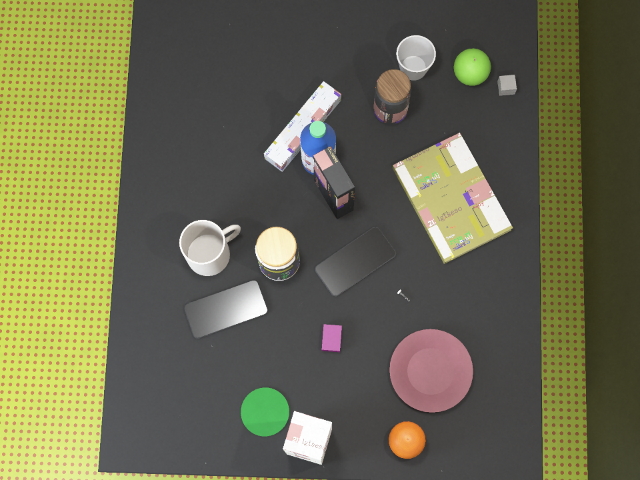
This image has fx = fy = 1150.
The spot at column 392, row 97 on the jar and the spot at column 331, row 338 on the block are 0.48 m apart.
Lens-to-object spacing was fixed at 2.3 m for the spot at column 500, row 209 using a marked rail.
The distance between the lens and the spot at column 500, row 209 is 2.3 m.
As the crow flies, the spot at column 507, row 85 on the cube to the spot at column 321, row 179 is 0.44 m.
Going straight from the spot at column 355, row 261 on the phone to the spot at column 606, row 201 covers 0.87 m.
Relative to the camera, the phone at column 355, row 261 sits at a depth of 2.29 m.
